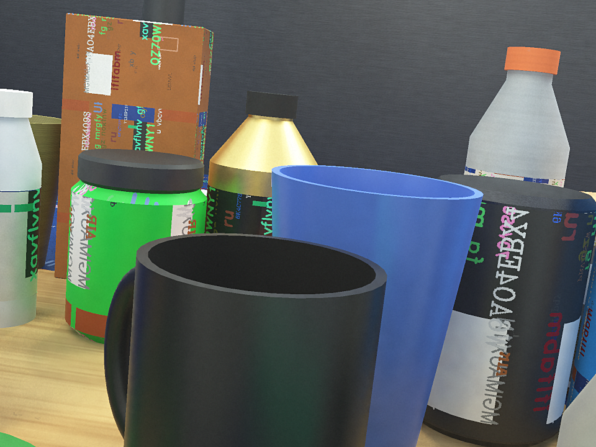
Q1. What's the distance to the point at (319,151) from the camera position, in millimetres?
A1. 1046

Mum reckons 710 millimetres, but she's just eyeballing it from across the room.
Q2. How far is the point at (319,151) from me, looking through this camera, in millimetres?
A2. 1046

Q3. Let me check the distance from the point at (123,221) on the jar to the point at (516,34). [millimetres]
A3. 732

